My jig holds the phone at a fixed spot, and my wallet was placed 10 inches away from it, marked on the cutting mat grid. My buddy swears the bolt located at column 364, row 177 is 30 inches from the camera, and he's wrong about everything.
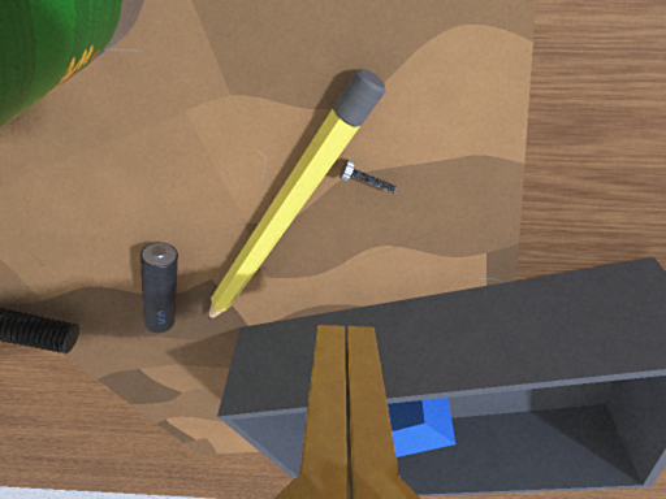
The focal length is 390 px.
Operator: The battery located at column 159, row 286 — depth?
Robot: 7 inches
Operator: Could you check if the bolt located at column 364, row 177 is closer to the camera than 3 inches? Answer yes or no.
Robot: no
